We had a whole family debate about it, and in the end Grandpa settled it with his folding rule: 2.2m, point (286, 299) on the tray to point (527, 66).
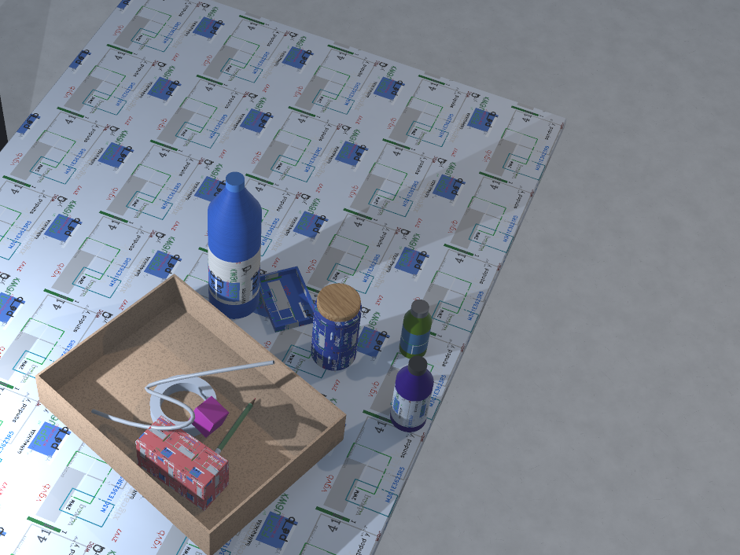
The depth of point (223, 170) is 3m.
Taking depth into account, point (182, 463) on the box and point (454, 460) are 1.4m apart.
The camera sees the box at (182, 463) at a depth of 2.4m.
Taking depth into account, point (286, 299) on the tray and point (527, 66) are 2.2m apart.
